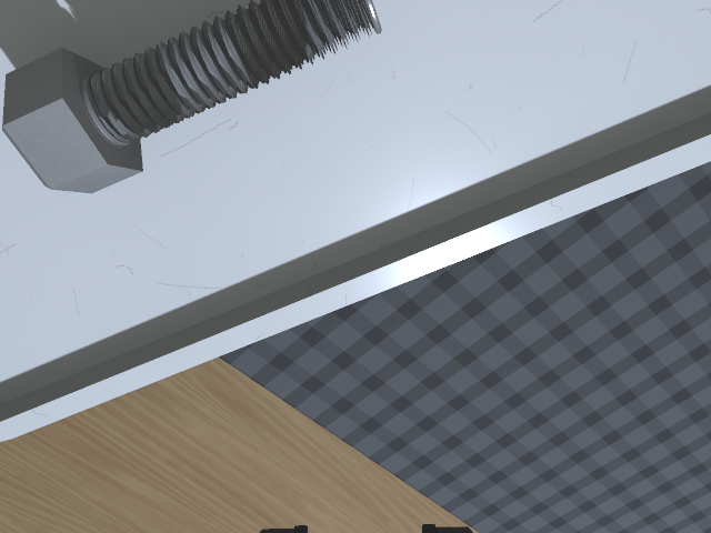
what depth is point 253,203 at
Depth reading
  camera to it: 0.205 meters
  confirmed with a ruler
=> 0.205 meters from the camera.
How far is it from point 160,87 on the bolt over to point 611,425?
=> It comes to 0.249 meters.
